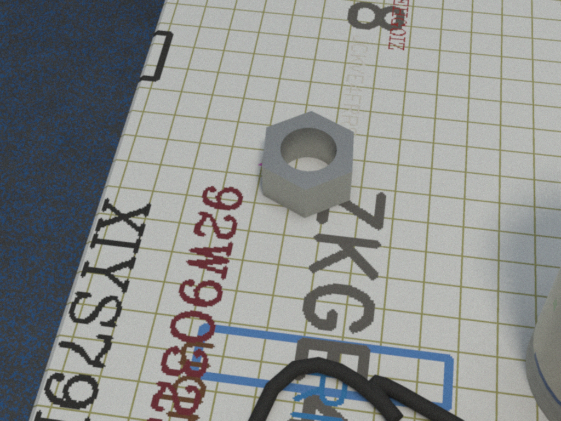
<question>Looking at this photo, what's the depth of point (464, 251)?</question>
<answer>The z-distance from the camera to point (464, 251) is 40.2 cm.</answer>
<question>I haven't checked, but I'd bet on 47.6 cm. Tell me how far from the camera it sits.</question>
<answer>The camera sees point (464, 251) at a depth of 40.2 cm.</answer>
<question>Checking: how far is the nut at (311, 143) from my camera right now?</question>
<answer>In camera coordinates, the nut at (311, 143) has a depth of 42.4 cm.</answer>
